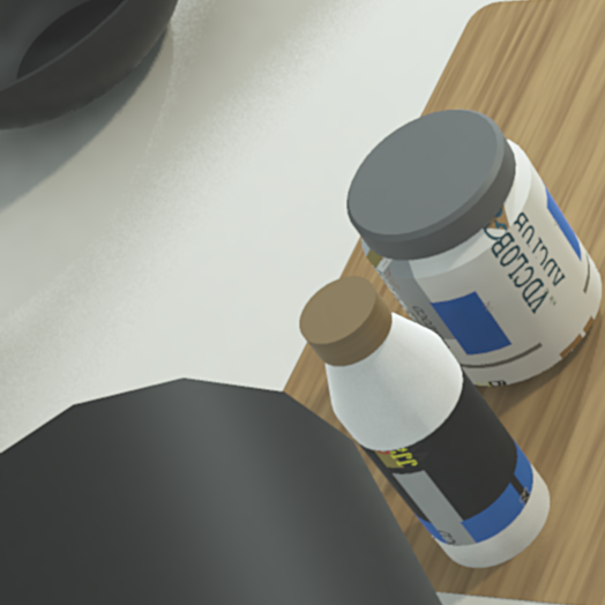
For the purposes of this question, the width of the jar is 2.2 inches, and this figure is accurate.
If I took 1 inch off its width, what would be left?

1.2 inches

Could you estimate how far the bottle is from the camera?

25.2 inches

